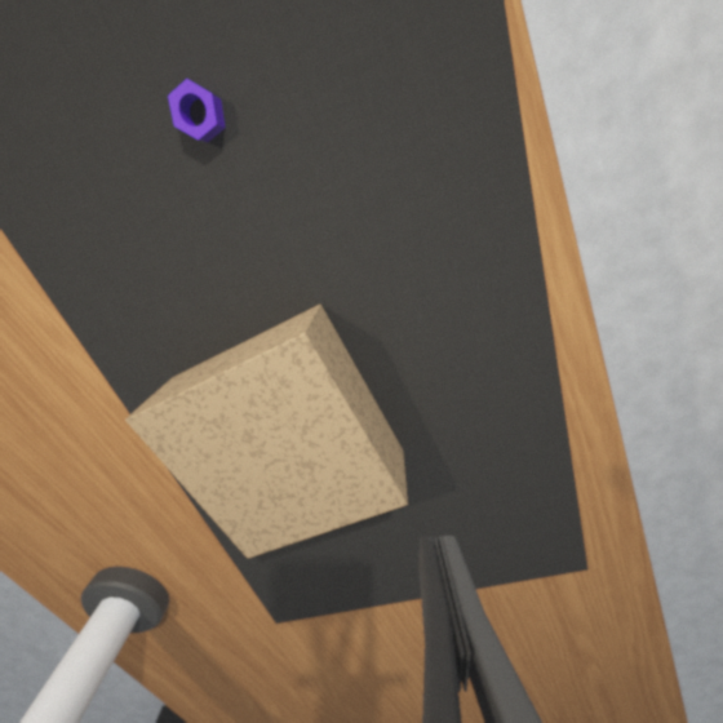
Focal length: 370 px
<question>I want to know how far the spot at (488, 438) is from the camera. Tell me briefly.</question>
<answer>The depth at the spot at (488, 438) is 12 inches.</answer>
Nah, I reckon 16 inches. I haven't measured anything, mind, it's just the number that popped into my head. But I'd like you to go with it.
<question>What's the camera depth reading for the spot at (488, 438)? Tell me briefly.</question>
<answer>The spot at (488, 438) sits 12 inches from the camera.</answer>
